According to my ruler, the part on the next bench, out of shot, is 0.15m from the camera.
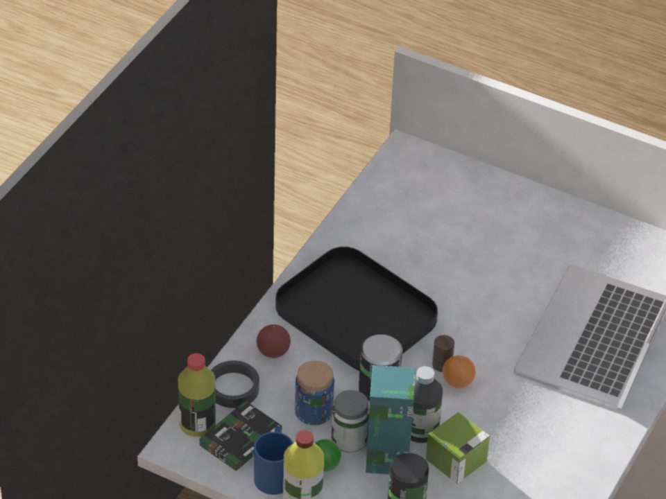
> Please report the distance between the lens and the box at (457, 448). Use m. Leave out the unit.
3.9
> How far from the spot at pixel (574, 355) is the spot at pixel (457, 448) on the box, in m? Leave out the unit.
0.4
